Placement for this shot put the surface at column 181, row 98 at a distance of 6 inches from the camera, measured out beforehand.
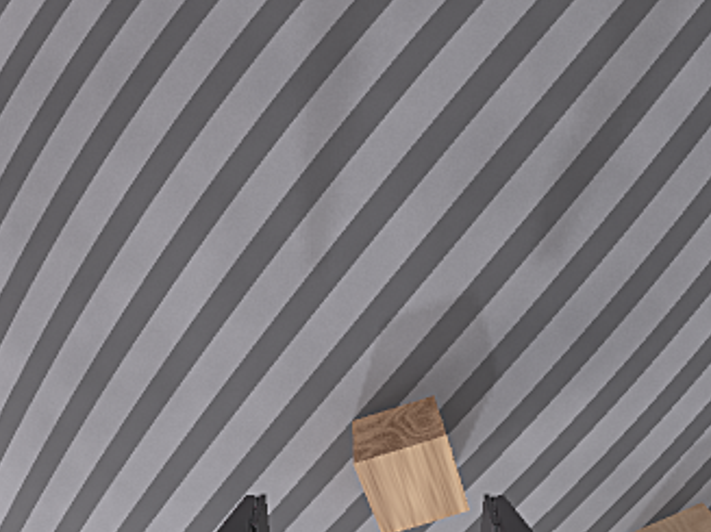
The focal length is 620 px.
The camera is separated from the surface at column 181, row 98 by 6 inches.
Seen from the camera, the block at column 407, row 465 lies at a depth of 6 inches.
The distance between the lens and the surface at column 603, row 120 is 6 inches.
